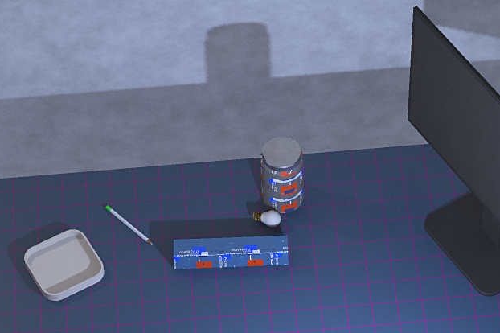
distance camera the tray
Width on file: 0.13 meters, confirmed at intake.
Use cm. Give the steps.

Actual size: about 13.0 cm (as stated)
Endpoints: (33, 279), (94, 250)
Apparent size = sqrt((94 - 33)^2 + (279 - 250)^2) = 68 px
Focal length: about 2120 px
Distance from the camera = focal length * actual size / apparent size = 2120 * 13.0 / 68 = 405.3 cm
